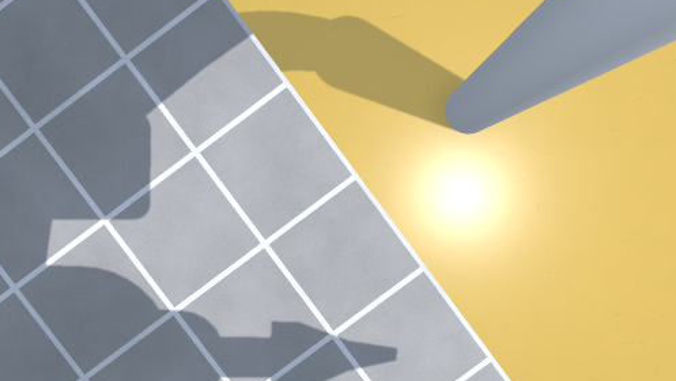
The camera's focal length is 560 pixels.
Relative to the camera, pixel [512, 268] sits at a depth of 107 centimeters.
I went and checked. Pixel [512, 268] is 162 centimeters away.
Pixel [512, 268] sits 162 centimeters from the camera.
